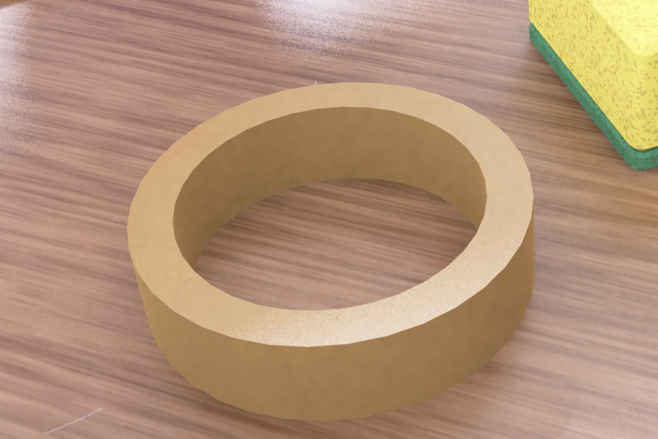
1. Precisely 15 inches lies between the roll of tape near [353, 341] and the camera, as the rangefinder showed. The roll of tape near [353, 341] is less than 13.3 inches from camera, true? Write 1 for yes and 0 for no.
0
